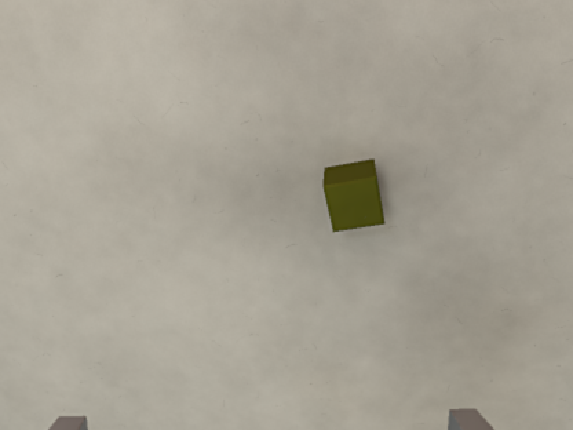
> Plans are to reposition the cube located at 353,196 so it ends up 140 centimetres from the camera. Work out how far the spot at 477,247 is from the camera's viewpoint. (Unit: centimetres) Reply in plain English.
Roughly 31.5 cm from the viewpoint.
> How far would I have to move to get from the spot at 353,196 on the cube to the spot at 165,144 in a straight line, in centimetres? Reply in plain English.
Around 12.1 cm, point to point.
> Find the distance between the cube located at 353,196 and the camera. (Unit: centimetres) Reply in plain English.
Roughly 27.5 cm.
